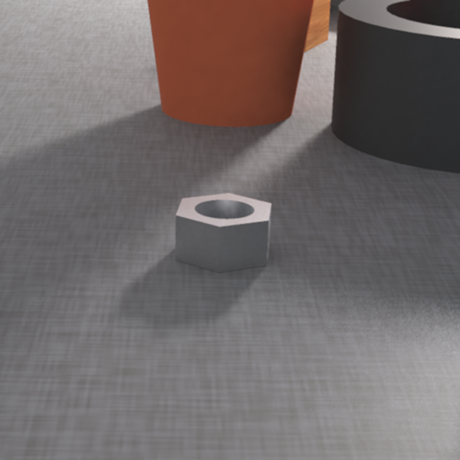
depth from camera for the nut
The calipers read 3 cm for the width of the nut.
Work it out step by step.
Actual span ≈ 3.0 cm, as given
Edges: (175, 232), (269, 233)
Apparent span = √((269 - 175)² + (233 - 232)²) = 94 px
Focal length ≈ 1210 px
Distance = focal length · actual span / apparent span = 1210 · 3.0 / 94 = 38.6 cm
